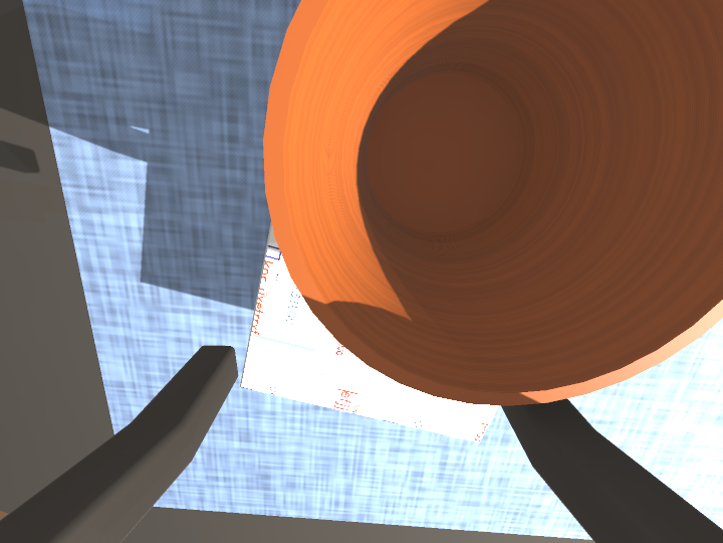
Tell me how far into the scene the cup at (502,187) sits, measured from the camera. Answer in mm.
125 mm

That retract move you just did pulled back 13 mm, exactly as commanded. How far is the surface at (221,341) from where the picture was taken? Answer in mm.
250 mm

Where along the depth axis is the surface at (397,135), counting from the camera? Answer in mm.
120 mm

